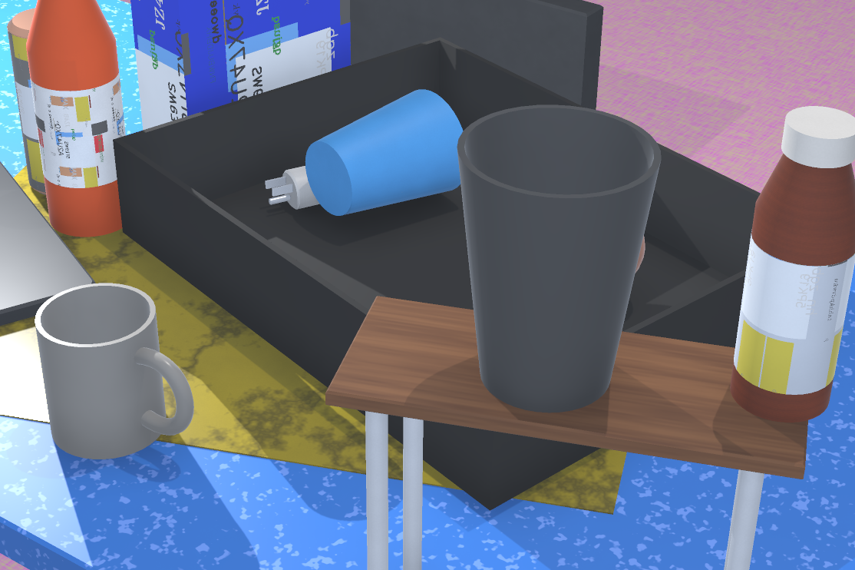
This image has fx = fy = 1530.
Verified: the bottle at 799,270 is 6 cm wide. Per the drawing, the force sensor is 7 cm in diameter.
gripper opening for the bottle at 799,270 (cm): 6
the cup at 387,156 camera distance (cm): 152
